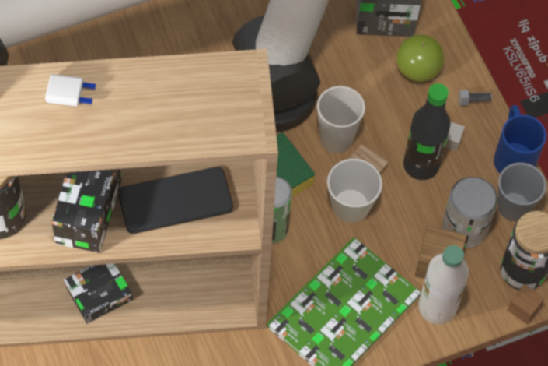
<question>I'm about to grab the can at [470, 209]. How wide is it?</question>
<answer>0.07 m</answer>
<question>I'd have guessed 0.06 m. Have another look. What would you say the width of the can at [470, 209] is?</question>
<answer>0.07 m</answer>
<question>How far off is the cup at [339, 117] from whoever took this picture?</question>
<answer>2.68 m</answer>
